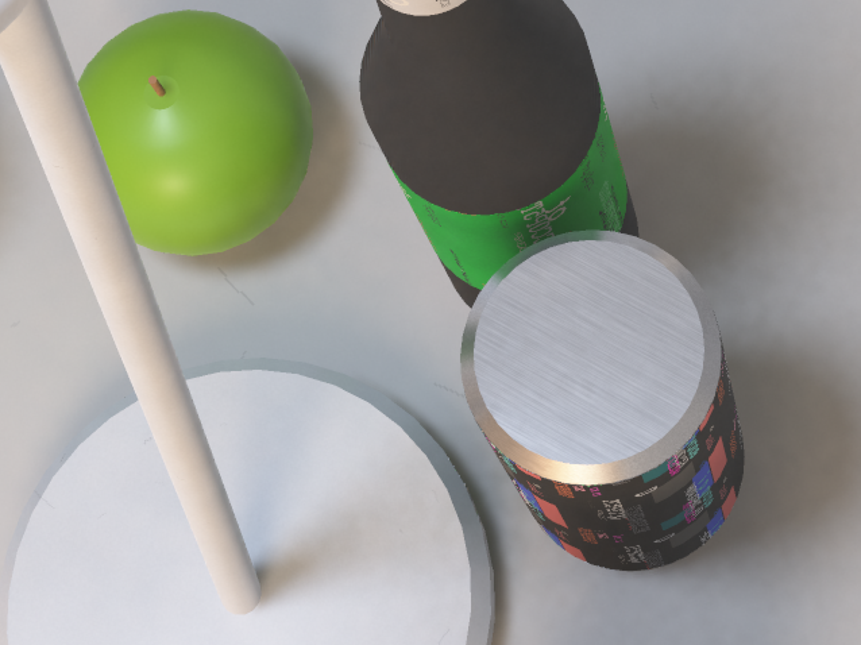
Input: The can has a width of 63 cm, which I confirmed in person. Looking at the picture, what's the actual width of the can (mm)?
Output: About 63 mm, going by the photo. Is 63 cm a typo?
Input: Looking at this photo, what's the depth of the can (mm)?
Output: 647 mm.
